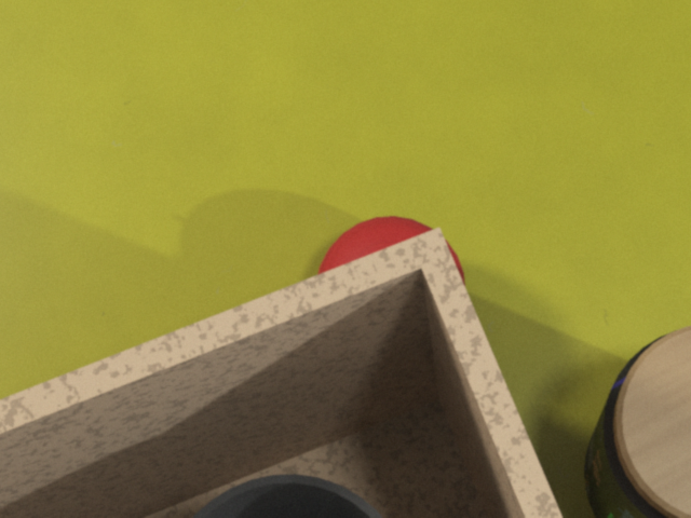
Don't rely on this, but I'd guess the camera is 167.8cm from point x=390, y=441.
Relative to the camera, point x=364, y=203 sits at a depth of 72cm.
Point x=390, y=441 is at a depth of 68.4cm.
